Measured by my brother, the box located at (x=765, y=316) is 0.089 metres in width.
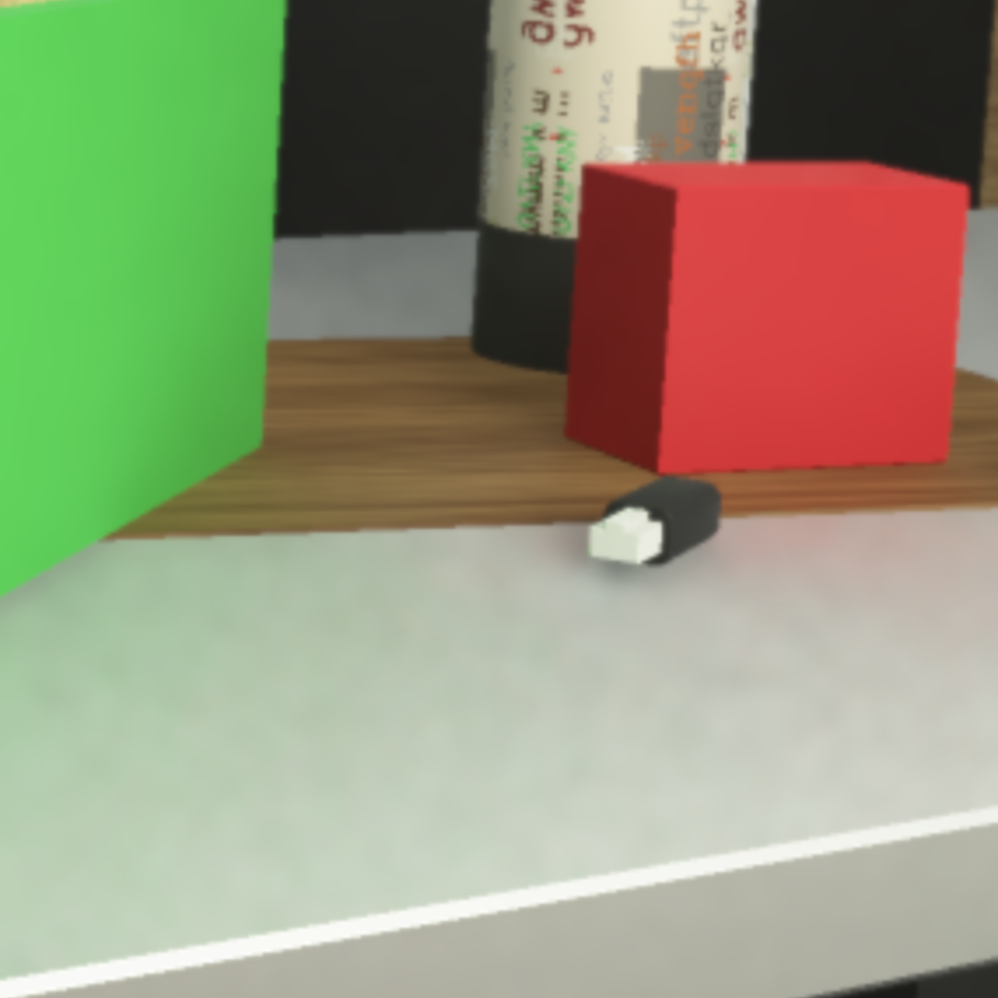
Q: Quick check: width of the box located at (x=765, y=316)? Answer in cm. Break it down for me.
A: Real span = 8.9 cm (your figure)
So the width is 8.9 cm.
